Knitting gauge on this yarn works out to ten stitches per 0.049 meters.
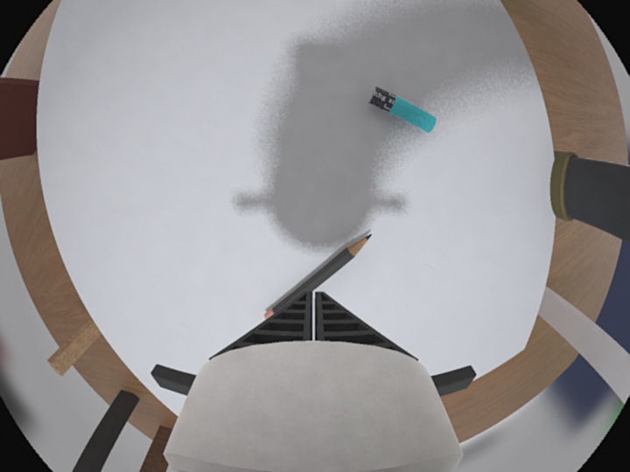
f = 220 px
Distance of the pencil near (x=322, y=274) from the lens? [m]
About 0.166 meters.
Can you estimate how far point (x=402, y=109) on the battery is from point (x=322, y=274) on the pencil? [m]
It's about 0.135 meters.
